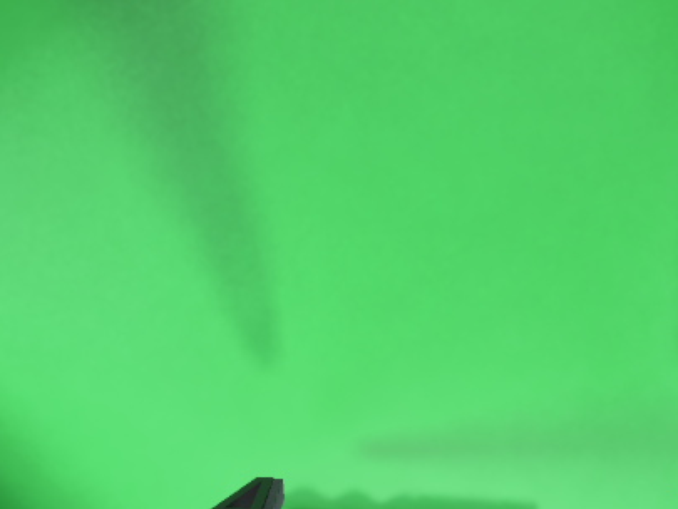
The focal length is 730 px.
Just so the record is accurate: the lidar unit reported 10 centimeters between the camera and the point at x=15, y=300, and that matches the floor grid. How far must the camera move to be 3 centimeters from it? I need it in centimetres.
7

